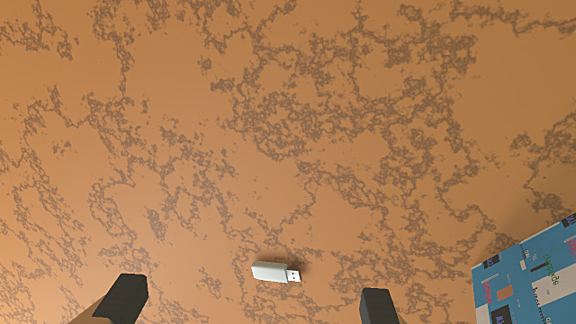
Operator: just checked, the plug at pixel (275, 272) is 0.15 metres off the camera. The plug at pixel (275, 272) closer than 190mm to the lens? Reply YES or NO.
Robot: YES
